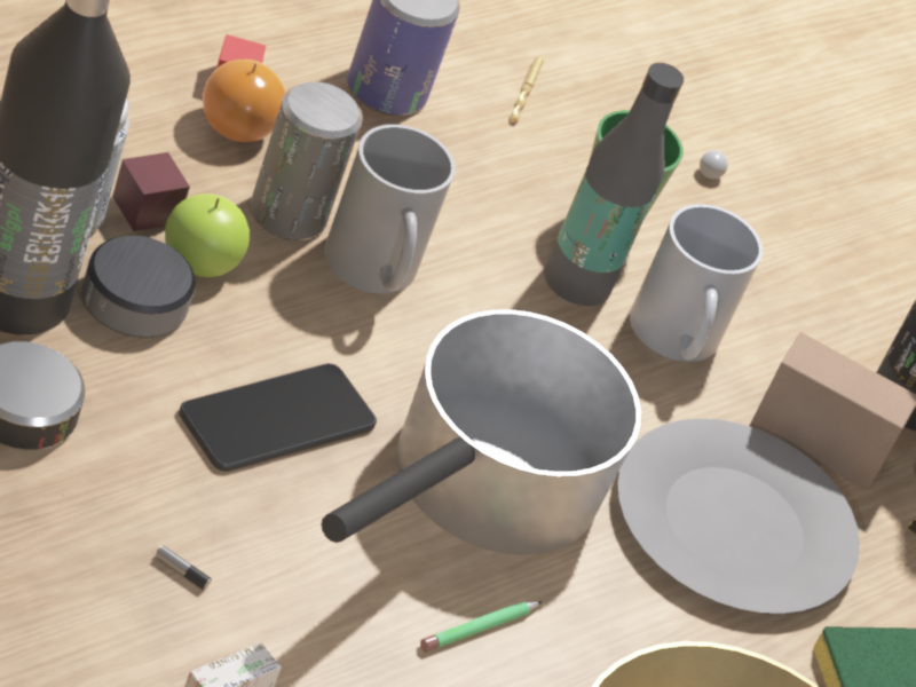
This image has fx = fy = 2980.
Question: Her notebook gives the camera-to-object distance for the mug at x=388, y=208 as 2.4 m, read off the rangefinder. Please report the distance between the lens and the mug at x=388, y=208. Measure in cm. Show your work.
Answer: Depth ≈ 240.0 cm (from the question)
So the depth is 240.0 cm.
